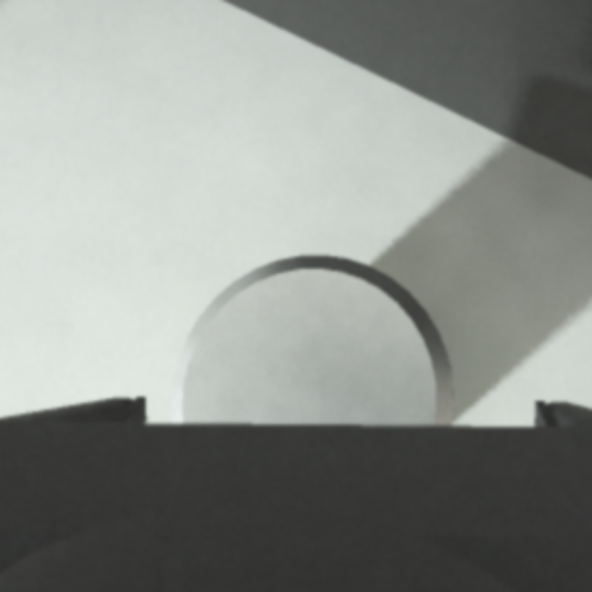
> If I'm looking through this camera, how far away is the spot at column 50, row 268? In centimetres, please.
32 cm
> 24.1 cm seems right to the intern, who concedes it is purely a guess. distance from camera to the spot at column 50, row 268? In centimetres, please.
32 cm
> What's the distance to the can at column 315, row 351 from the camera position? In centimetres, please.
17.3 cm
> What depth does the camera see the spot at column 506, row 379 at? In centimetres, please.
28.1 cm
